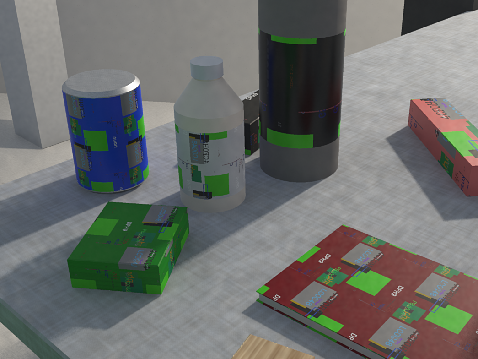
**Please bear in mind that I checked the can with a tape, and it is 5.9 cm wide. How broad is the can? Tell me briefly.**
5.9 cm

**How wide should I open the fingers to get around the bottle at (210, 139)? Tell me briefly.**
5.2 cm

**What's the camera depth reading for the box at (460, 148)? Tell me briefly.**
Depth: 54.8 cm.

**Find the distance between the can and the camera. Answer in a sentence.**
That's 49.7 cm.

